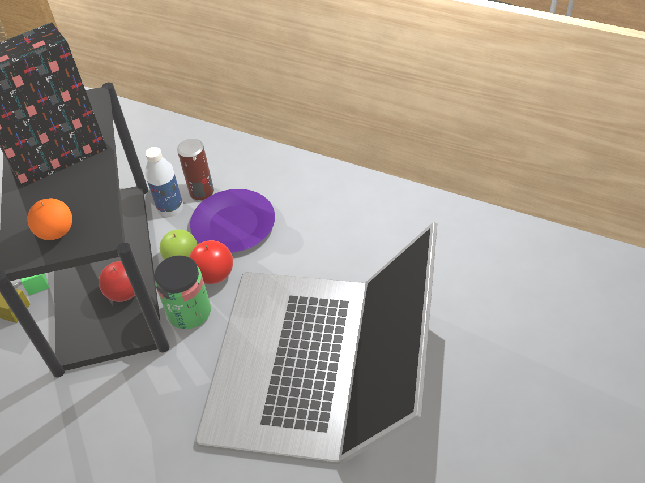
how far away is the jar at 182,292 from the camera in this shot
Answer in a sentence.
The jar at 182,292 sits about 1.32 m away.
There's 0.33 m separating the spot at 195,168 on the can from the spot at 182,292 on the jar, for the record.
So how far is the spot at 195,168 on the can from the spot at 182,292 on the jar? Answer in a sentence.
It comes to 0.33 m.
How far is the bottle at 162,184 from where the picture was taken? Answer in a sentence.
The depth is 1.56 m.
